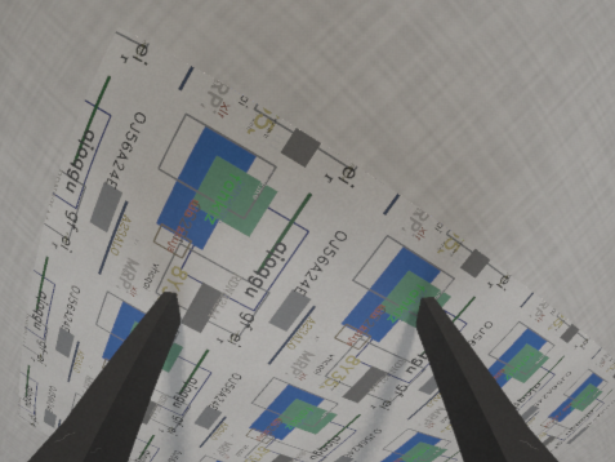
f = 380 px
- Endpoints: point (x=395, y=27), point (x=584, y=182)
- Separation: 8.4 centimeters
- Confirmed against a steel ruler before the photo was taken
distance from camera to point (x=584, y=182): 10.6 centimeters
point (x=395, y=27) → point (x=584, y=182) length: 8.4 centimeters
